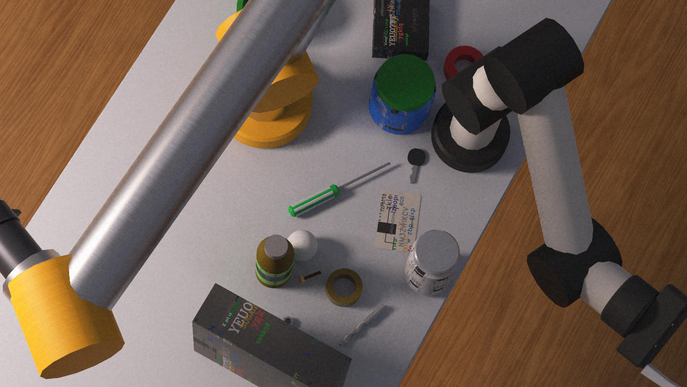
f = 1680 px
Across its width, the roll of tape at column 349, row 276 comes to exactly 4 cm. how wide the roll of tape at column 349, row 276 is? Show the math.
Physical size = 4.0 cm (given)
No estimate is needed, so the answer is 4.0 cm.
